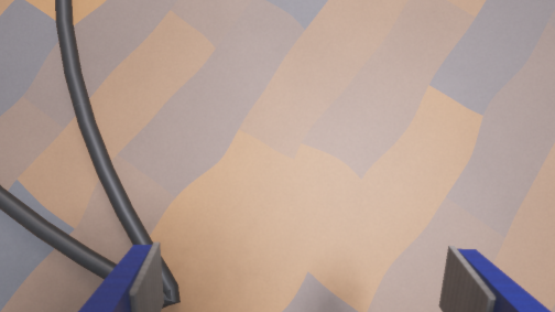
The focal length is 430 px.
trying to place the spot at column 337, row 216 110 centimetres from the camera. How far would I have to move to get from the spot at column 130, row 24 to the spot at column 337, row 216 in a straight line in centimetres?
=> 12.3
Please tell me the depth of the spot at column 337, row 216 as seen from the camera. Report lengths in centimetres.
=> 17.5
